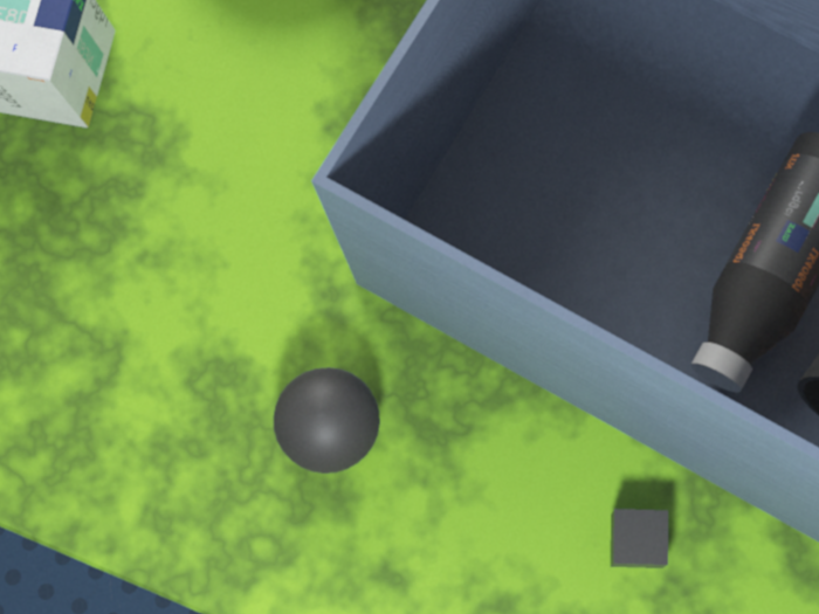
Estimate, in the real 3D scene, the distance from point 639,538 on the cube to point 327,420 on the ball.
Estimated: 17.4 centimeters.
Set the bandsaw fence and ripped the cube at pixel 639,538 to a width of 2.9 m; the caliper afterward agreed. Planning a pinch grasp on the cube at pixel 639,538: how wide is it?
Roughly 2.9 centimeters. The 2.9 m figure must have the wrong number or unit.
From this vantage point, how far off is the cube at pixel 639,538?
Maybe 70.8 centimeters.
